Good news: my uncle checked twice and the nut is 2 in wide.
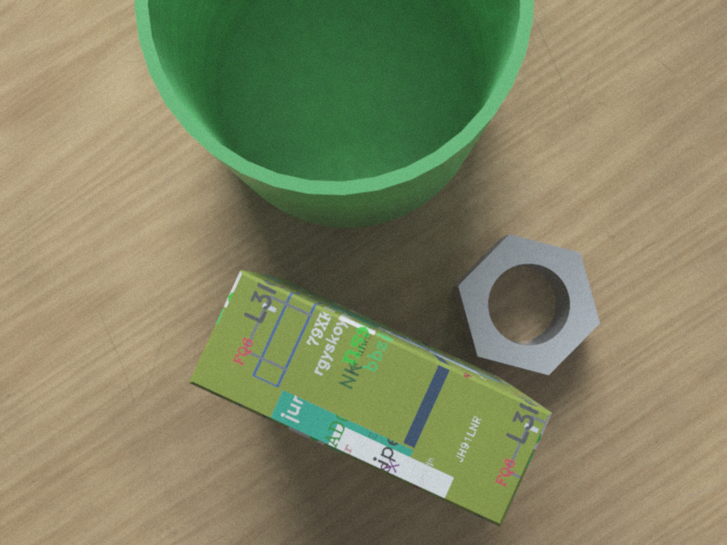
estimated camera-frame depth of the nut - 11 in
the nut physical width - 2 in
